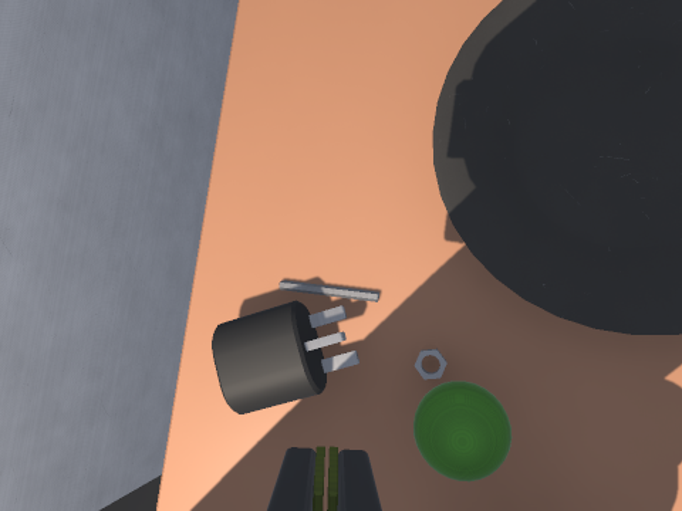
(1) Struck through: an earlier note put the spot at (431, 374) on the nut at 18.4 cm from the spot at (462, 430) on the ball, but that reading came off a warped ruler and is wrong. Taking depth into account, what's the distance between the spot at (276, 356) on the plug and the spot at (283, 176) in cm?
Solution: roughly 9.7 cm
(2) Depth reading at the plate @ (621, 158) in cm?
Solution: roughly 22.4 cm
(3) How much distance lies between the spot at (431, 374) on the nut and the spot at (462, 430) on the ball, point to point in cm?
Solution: roughly 3.9 cm
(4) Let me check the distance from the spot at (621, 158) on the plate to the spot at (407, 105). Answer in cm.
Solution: roughly 10 cm
